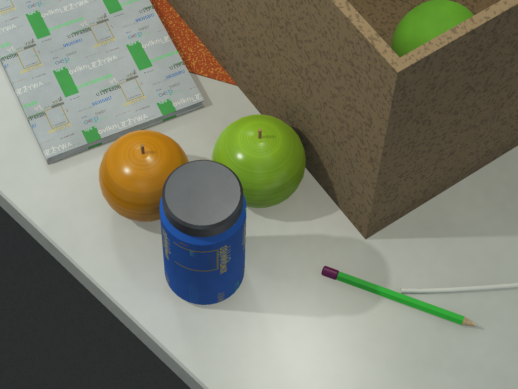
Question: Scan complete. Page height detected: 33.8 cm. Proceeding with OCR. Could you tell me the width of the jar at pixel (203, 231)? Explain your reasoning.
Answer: Depth: about 92.6 cm
Edge pixels: (161, 232), (245, 232)
Span in the image = 245 - 161 = 84 px
Focal length: about 1300 px
Actual span = depth * span in the image / focal length = 92.6 * 84 / 1300 = 6.0 cm
